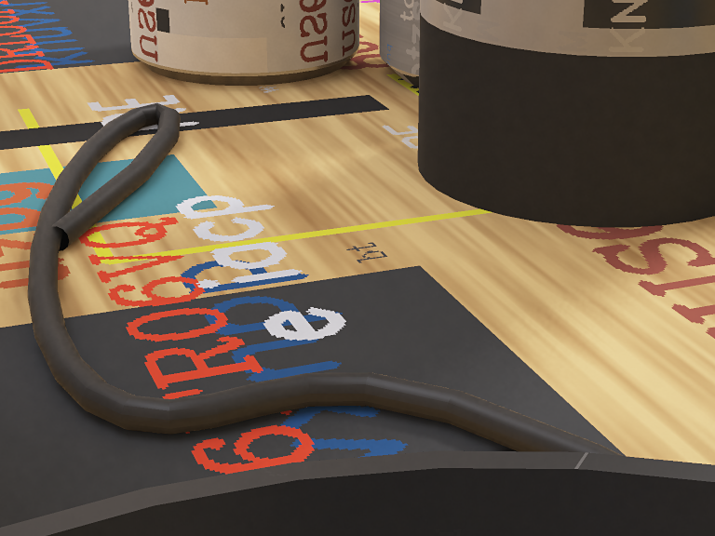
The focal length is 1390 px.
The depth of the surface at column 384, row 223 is 32cm.
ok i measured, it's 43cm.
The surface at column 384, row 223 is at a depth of 43cm.
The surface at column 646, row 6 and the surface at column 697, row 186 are 6.1cm apart.
